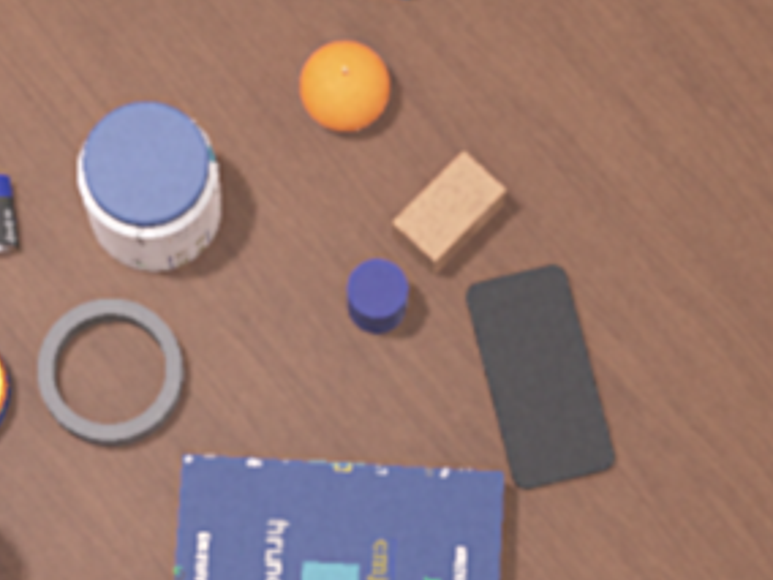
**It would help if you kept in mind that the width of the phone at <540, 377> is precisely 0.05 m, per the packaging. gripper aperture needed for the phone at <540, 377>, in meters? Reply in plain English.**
The width across the phone at <540, 377> works out to 0.05 m.

